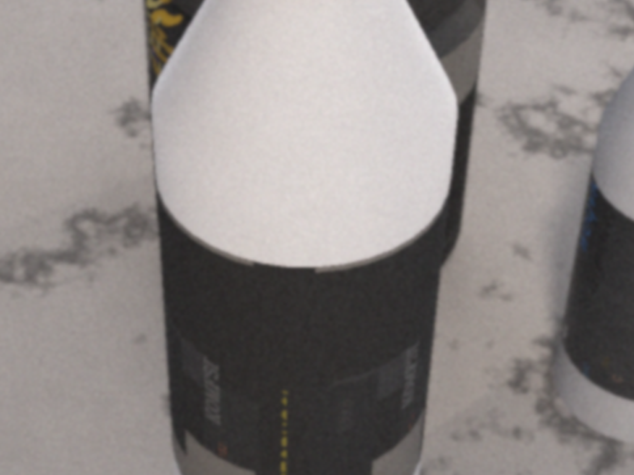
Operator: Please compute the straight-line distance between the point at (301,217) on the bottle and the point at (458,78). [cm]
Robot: 11 cm
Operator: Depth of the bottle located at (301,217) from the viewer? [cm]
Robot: 27 cm
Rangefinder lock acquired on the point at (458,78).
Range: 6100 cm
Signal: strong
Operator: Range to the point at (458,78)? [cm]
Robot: Roughly 37 cm. The 6100 cm figure must have the wrong number or unit.
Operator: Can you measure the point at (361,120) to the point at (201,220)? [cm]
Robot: 4 cm
